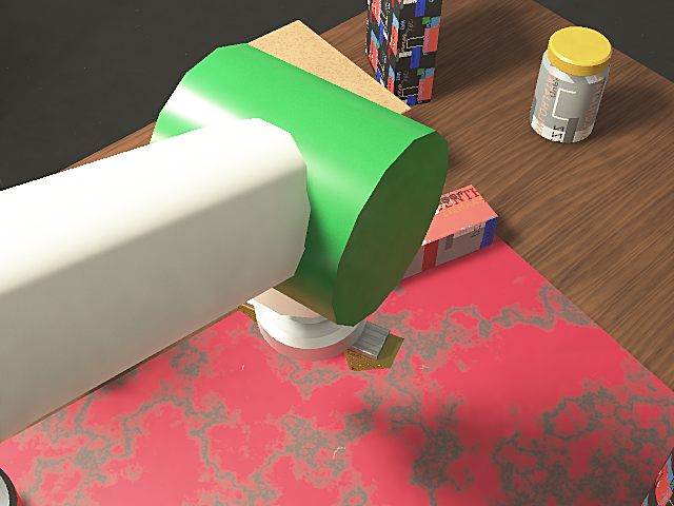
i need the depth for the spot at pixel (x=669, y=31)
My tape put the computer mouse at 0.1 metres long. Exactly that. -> Approximately 2.376 metres
